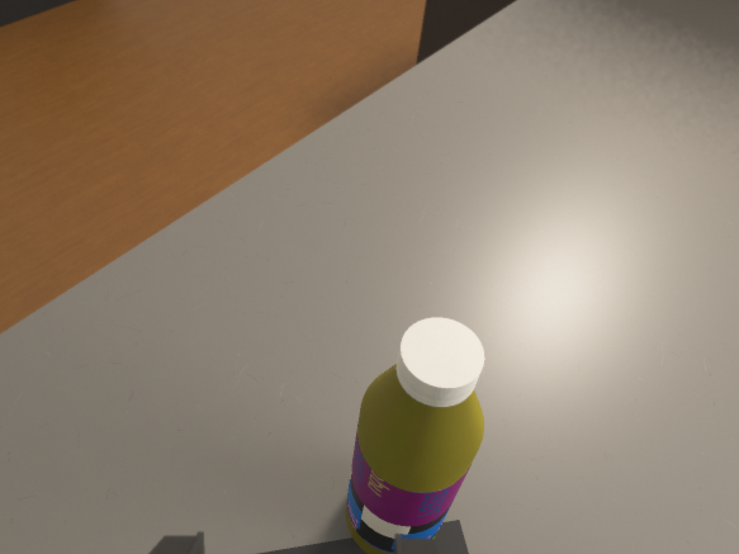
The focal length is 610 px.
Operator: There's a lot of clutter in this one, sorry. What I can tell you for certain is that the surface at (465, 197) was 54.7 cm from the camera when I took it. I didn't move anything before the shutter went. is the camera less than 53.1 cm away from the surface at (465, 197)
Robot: no
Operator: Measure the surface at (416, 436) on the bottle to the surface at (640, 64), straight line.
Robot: 65.8 cm
